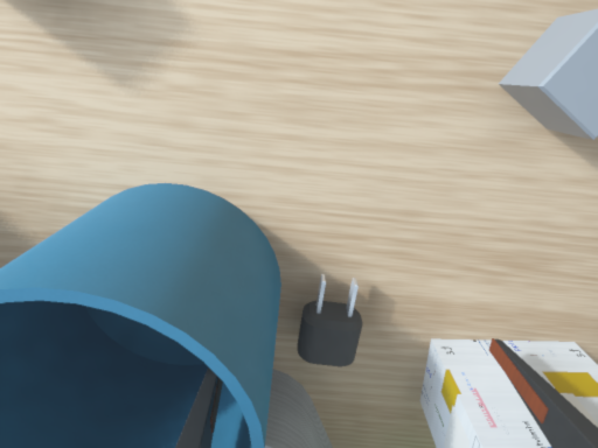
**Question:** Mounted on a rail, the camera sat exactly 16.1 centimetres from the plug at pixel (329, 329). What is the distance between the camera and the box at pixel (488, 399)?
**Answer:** 15.1 centimetres.

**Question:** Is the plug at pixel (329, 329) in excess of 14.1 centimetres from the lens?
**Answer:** Yes.

